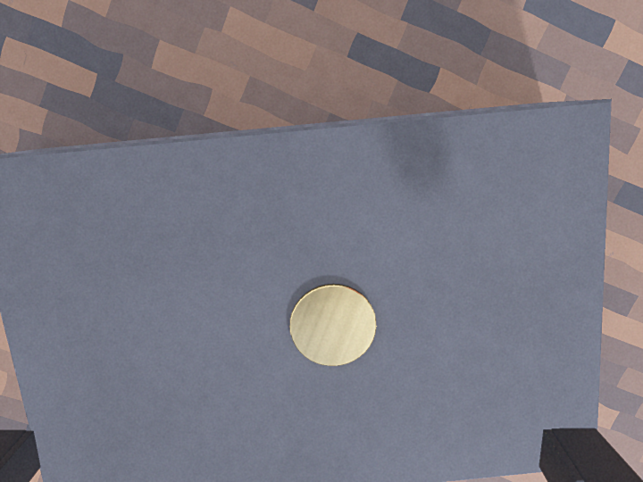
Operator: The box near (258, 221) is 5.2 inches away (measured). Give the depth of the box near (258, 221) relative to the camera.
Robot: 5.2 inches, as you mentioned.
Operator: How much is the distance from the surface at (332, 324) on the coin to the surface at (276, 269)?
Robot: I get 0.8 inches.
